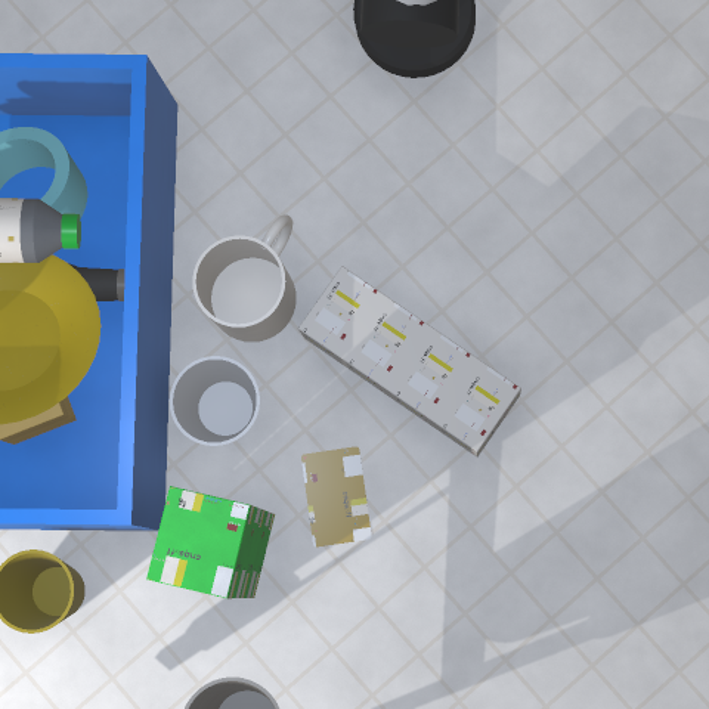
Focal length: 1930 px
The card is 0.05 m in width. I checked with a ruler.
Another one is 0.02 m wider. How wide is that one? 0.07 m
